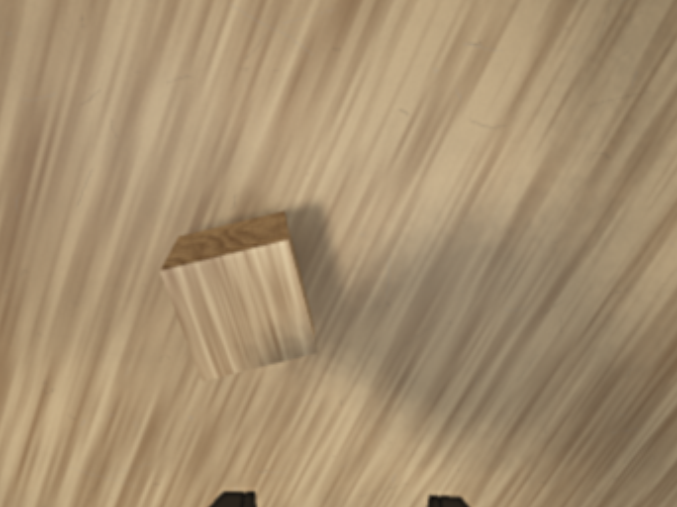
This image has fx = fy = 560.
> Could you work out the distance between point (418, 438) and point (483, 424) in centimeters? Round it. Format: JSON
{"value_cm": 3}
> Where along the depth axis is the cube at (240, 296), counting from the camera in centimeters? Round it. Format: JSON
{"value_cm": 18}
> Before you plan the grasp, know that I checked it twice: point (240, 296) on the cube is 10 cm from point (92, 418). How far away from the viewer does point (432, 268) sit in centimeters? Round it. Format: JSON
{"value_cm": 22}
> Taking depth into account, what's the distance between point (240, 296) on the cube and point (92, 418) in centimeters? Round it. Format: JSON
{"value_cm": 10}
